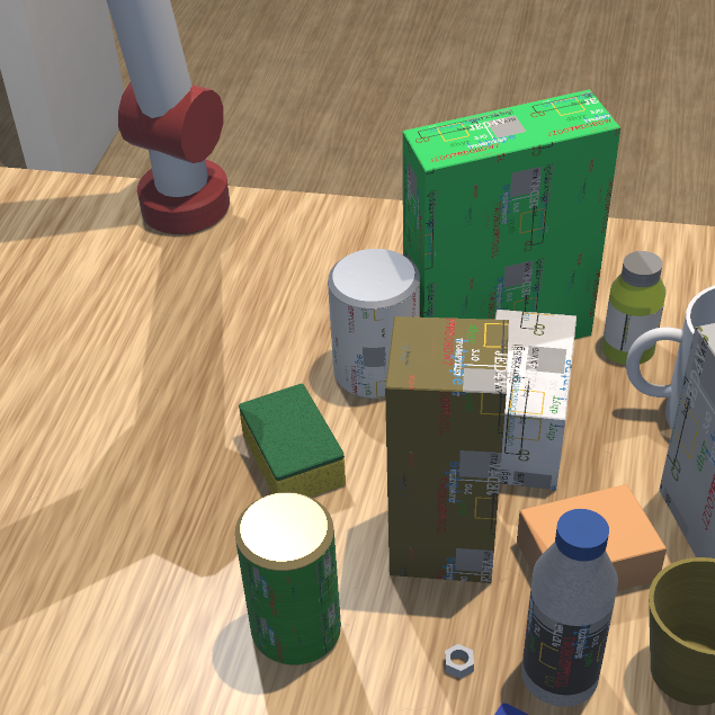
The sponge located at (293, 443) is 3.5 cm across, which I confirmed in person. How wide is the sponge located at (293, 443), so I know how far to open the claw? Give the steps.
True size = 3.5 cm (your figure)
Answer: 3.5 cm
